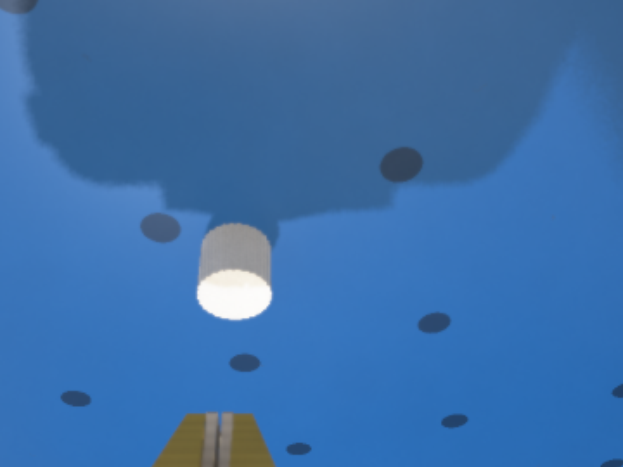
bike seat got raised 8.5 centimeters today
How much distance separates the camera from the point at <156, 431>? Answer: 21.3 centimeters
